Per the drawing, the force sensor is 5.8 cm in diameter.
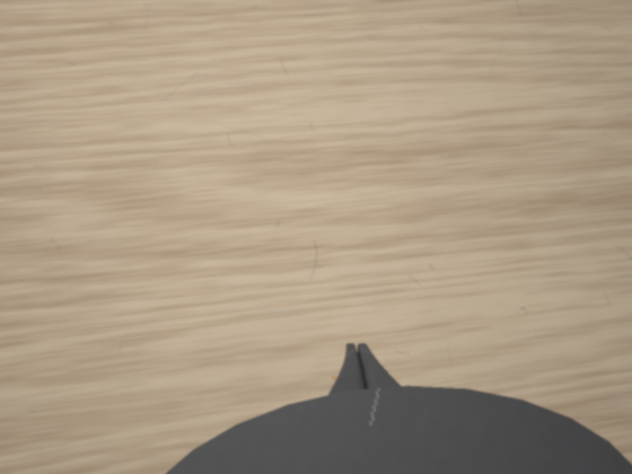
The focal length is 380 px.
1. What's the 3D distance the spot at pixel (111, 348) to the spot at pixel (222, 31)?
21.7 cm.
